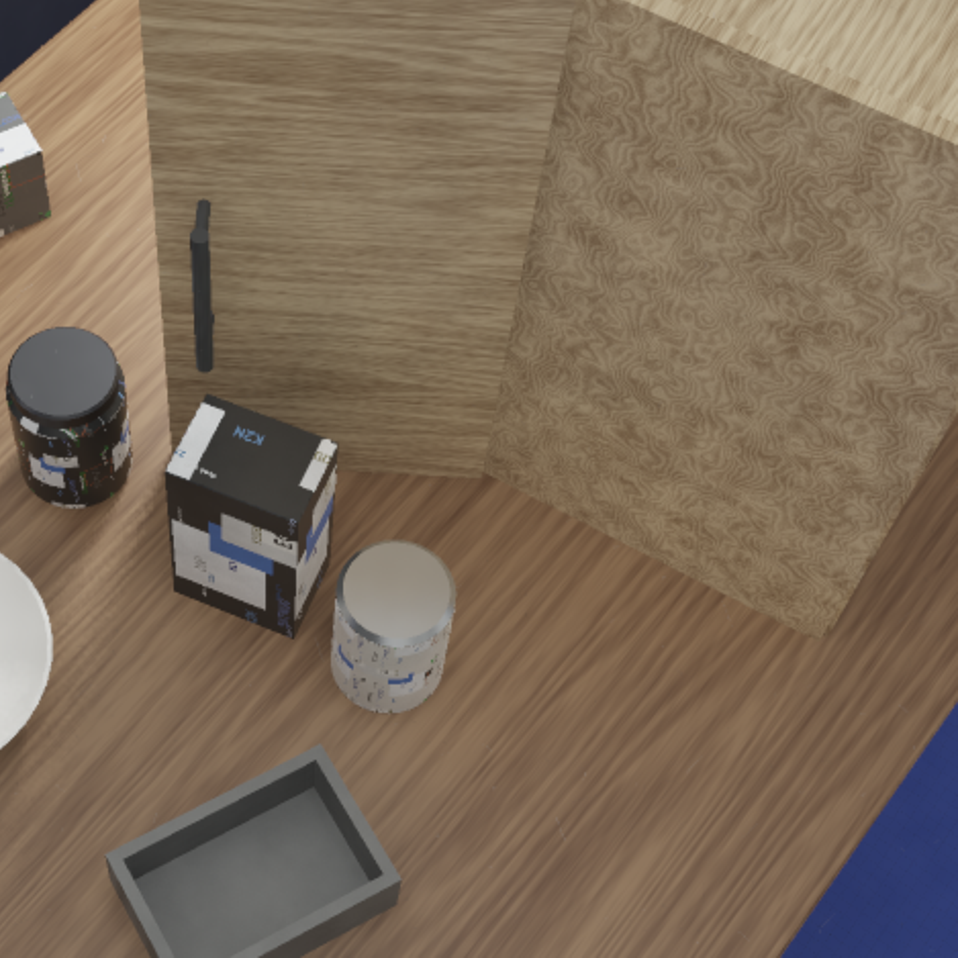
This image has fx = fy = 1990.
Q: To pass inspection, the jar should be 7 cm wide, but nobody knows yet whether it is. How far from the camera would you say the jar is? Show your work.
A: Physical span: about 7.4 cm
Edge pixels: (13, 423), (127, 411)
Apparent span = sqrt((127 - 13)^2 + (423 - 411)^2) = 115 px
Depth = focal length * physical span / apparent span = 1990 * 7.4 / 115 = 128.1 cm
